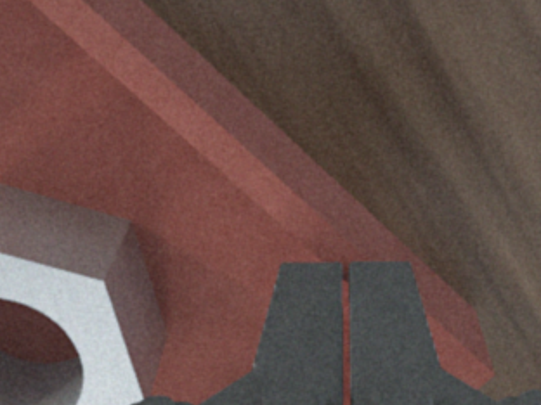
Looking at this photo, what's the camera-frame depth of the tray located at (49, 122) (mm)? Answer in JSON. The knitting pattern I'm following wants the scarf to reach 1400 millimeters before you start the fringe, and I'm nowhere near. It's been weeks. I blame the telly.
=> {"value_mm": 143}
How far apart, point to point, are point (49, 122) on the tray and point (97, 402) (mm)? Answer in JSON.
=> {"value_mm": 43}
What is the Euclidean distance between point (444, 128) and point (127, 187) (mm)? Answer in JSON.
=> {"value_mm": 52}
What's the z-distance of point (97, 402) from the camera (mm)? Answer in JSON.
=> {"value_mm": 139}
